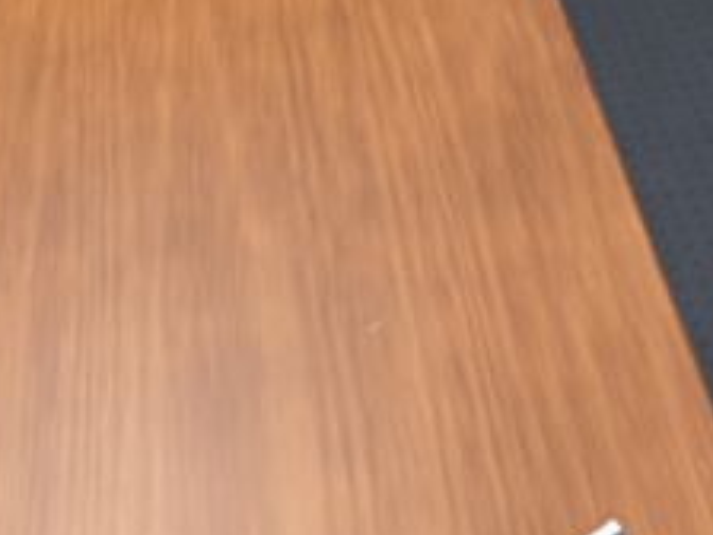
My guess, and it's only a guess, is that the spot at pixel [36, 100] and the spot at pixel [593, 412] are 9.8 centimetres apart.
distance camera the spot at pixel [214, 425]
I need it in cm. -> 24.2 cm
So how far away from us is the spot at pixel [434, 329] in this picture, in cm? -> 25.5 cm
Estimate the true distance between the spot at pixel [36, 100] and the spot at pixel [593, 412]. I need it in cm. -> 20.7 cm
